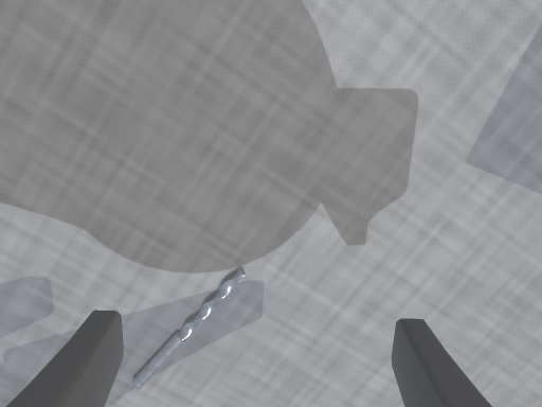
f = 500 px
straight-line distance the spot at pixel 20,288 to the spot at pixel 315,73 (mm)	109
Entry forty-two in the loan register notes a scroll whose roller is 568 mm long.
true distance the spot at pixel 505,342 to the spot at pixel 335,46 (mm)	115
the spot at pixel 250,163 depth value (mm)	142
